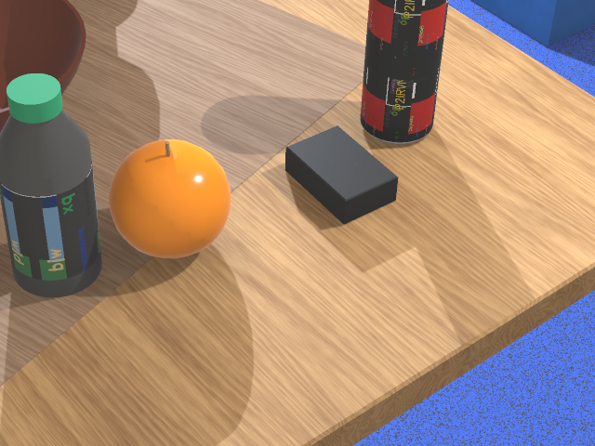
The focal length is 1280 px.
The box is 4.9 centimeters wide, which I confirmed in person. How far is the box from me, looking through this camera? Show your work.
True size: about 4.9 cm (from the question)
Endpoints: (317, 199), (364, 148)
Size in pixels = sqrt((364 - 317)^2 + (199 - 148)^2) = 69 px
Distance = focal length * true size / size in pixels = 1280 * 4.9 / 69 = 90.9 cm
